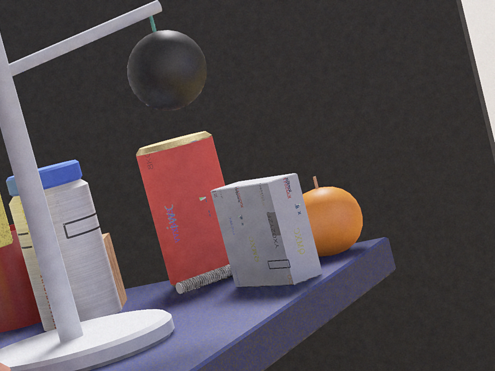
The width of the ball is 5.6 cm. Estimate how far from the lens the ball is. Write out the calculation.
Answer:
Actual size ~ 5.6 cm (from the question)
Endpoints: (127, 70), (206, 70)
Size in pixels = 206 - 127 = 79 px
Focal length ~ 1520 px
Depth = focal length * actual size / size in pixels = 1520 * 5.6 / 79 = 107.7 cm
